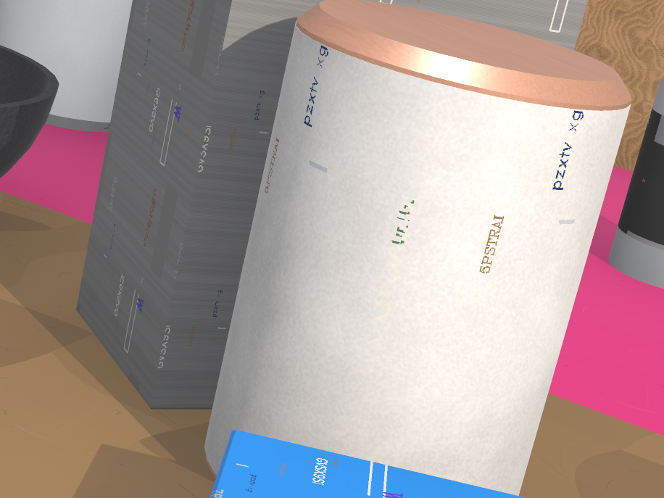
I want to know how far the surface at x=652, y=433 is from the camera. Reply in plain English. It's about 16.8 inches away.
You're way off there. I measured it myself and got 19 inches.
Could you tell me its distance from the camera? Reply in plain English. Using the given value, 19 inches.
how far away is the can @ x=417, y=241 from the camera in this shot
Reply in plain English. 13 inches from the camera.
